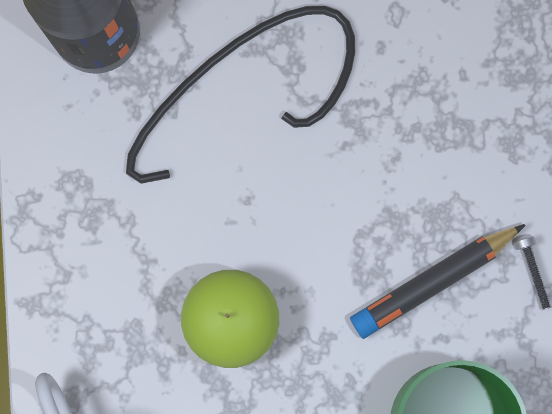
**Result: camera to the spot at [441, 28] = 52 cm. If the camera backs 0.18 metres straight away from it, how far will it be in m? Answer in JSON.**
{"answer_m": 0.7}

